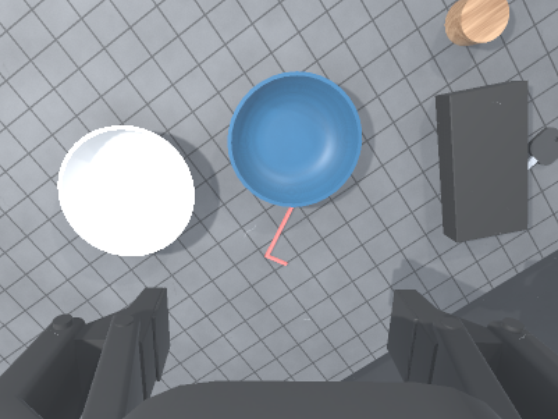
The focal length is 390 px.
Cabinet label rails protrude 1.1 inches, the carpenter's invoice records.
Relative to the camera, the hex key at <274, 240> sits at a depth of 13.6 inches.
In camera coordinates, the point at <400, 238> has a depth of 14.3 inches.
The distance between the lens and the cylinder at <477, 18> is 11.5 inches.
